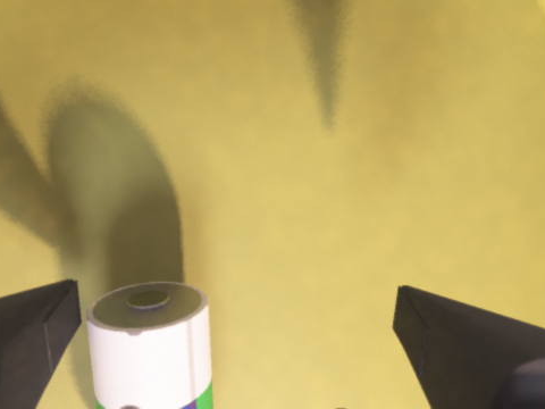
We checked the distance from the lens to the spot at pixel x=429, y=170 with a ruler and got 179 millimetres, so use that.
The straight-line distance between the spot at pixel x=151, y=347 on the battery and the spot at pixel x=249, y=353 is 59 millimetres.
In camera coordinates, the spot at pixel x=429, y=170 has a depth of 179 millimetres.
